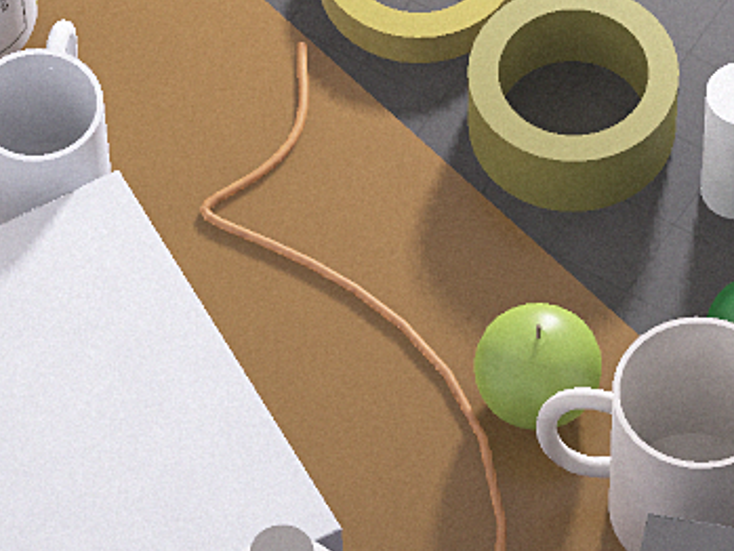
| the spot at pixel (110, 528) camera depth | 2.8 m |
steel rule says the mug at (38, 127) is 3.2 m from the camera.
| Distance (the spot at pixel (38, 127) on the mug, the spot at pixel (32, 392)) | 0.2 m |
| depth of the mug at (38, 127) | 3.2 m |
